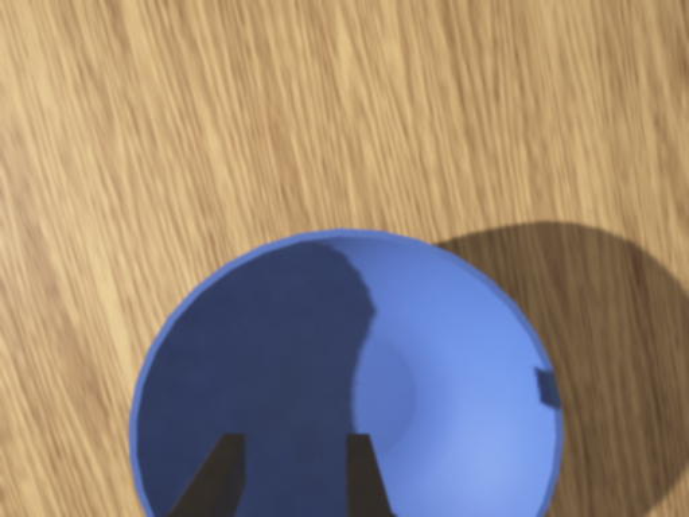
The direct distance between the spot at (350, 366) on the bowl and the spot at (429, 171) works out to 10.2 centimetres.
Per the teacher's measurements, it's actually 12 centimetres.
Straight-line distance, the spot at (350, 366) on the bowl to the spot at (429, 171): 12 centimetres.
